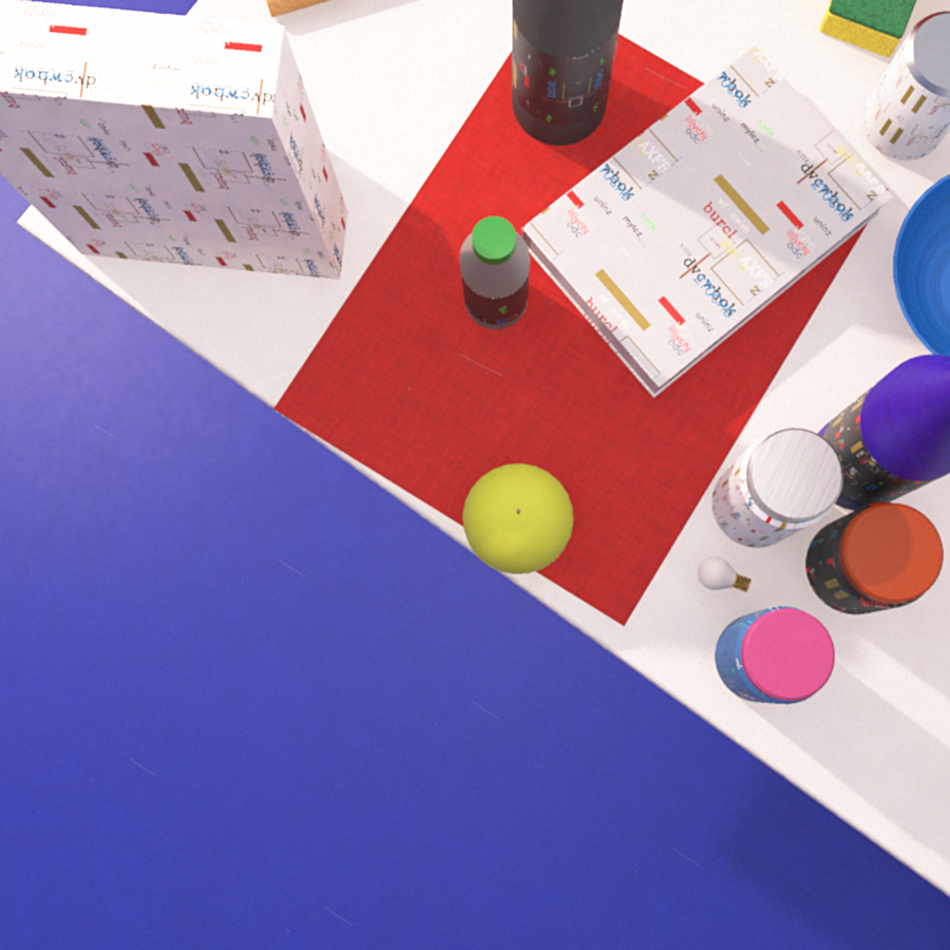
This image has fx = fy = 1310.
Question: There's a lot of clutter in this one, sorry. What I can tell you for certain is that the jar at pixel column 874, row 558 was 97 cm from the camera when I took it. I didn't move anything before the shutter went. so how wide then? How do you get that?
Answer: Distance = 97.0 cm (your figure)
Opposite edges: (851, 512), (898, 607)
Apparent span = sqrt((898 - 851)^2 + (607 - 512)^2) = 106 px
Real span = distance * apparent span / focal length = 97.0 * 106 / 1310 = 7.8 cm
